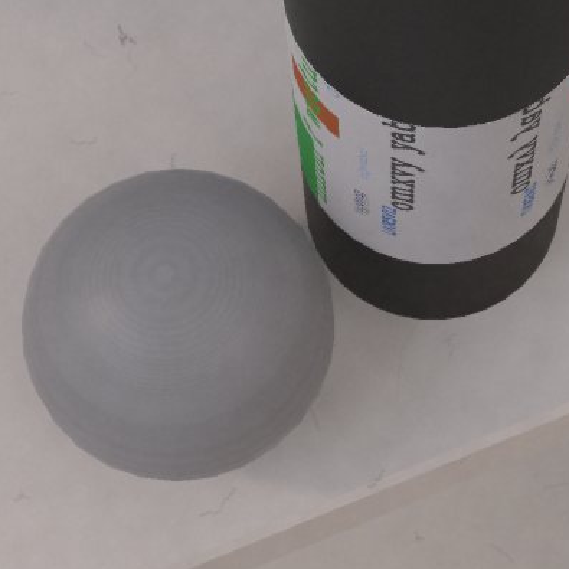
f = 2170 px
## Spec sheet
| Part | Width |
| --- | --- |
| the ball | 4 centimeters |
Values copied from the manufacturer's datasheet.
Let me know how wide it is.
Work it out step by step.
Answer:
Physical span ≈ 4.0 cm (from the question)
No estimate is needed, so the answer is 4.0 cm.
